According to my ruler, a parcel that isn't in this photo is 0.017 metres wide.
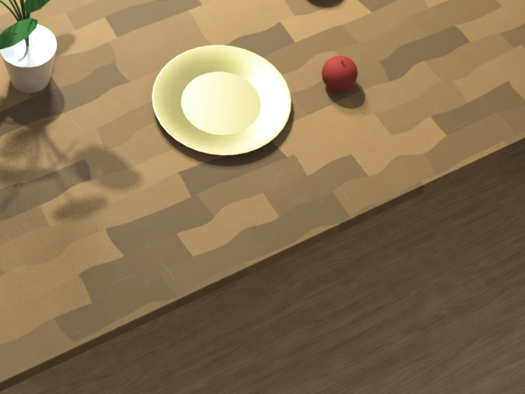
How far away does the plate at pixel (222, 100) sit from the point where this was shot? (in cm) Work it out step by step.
Actual size ≈ 25.6 cm
Endpoints: (153, 93), (290, 106)
Apparent size = √((290 − 153)² + (106 − 93)²) = 138 px
Focal length ≈ 1290 px
Distance from the camera = focal length × actual size ÷ apparent size = 1290 × 25.6 ÷ 138 = 239.3 cm
